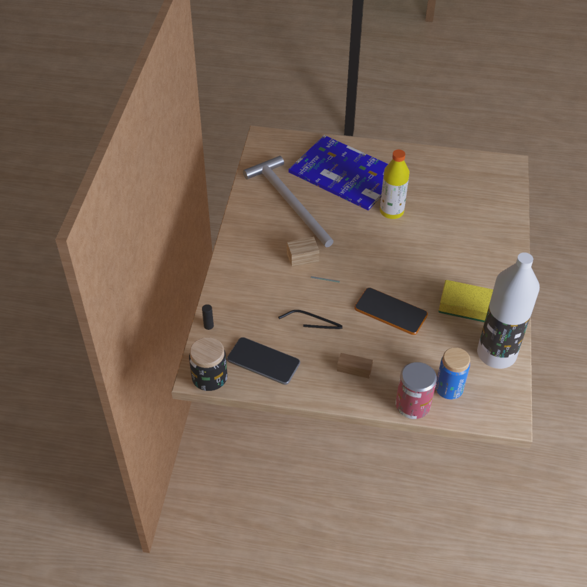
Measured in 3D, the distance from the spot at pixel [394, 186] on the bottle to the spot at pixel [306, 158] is 0.3 meters.
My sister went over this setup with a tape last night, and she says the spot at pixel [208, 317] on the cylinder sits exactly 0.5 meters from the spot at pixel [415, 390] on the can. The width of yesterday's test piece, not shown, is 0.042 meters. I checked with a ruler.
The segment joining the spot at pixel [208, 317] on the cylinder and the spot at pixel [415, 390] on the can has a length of 0.5 meters.
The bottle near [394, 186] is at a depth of 2.2 meters.
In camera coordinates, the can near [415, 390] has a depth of 1.8 meters.
